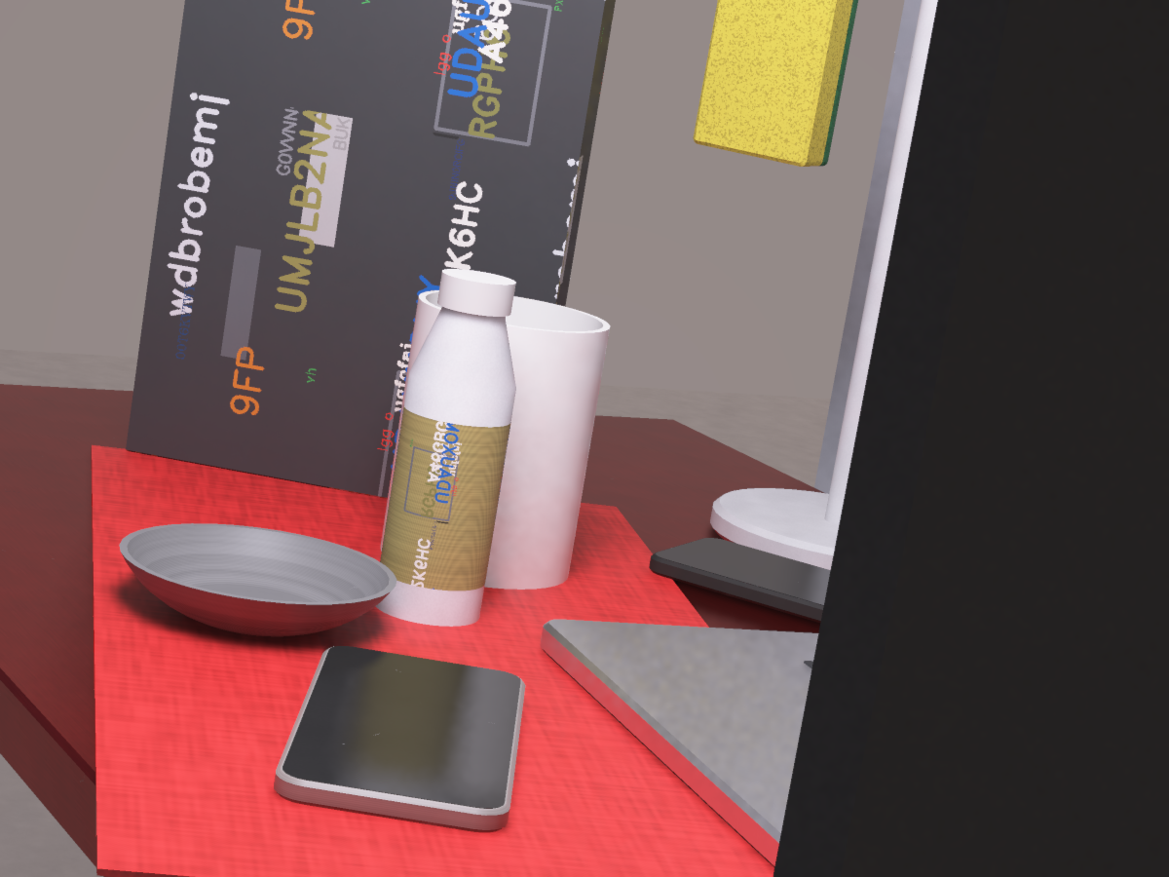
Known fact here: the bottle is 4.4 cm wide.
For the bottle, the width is 4.4 cm.
